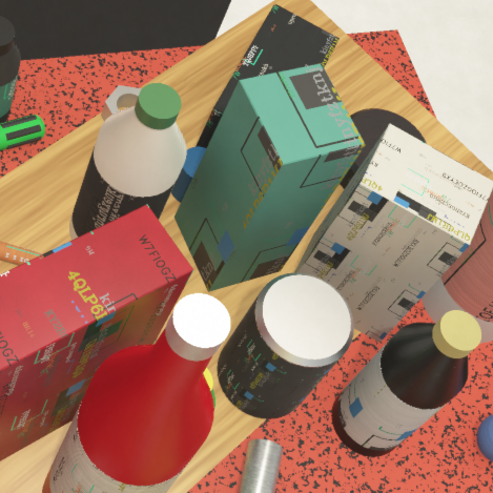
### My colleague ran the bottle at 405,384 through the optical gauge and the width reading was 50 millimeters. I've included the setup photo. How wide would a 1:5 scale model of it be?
That comes to 10 millimeters.

